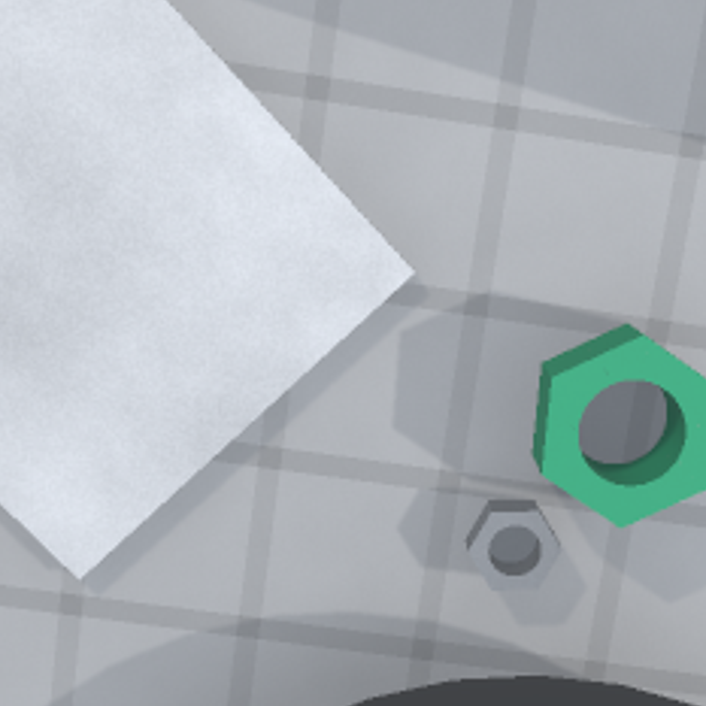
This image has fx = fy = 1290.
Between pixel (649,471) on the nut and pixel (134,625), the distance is 108mm.
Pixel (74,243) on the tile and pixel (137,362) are 25mm apart.
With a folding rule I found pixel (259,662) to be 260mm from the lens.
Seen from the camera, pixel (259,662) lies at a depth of 260mm.
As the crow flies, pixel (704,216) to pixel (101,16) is 117mm.
